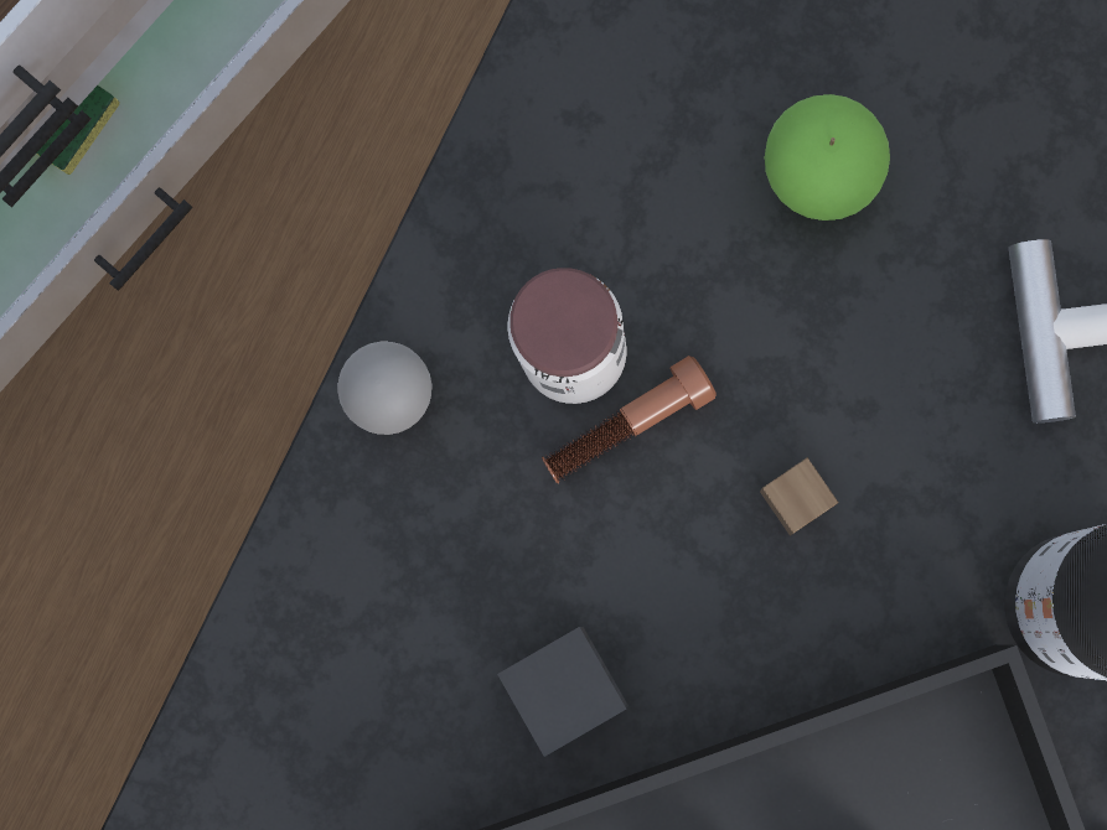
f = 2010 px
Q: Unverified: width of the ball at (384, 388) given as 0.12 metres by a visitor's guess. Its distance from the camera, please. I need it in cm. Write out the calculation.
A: Physical size: about 5.5 cm
Edges: (339, 388), (430, 388)
Size in the image = 430 - 339 = 91 px
Distance = focal length * physical size / size in the image = 2010 * 5.5 / 91 = 121.5 cm
